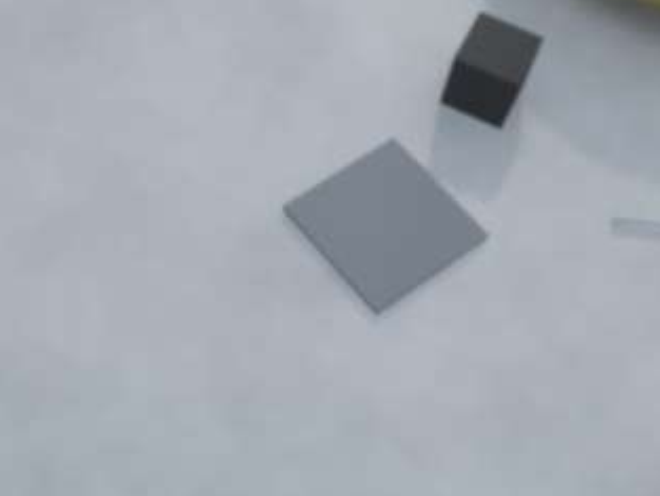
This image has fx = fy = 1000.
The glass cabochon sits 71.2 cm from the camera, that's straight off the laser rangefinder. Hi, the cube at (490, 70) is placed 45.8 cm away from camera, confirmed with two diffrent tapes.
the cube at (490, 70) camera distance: 45.8 cm
